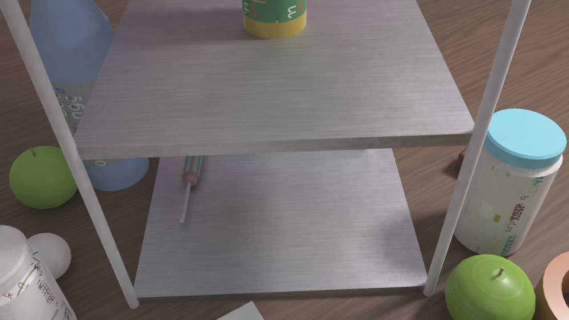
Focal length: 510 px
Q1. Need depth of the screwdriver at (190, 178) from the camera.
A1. approx. 56.6 cm

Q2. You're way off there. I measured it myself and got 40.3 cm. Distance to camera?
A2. 40.3 cm

